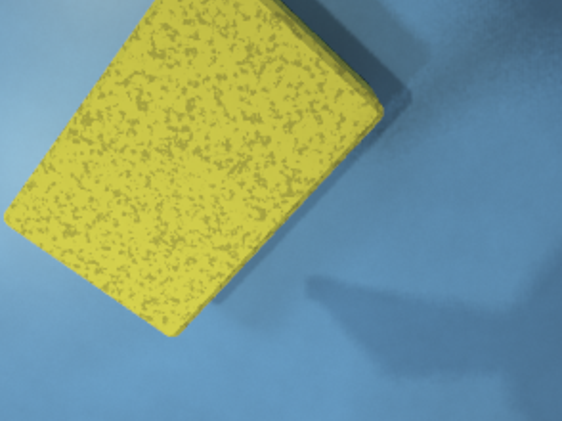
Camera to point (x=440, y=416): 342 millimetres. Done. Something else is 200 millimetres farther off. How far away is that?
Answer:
542 millimetres
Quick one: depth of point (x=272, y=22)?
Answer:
223 millimetres
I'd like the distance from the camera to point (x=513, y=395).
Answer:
336 millimetres
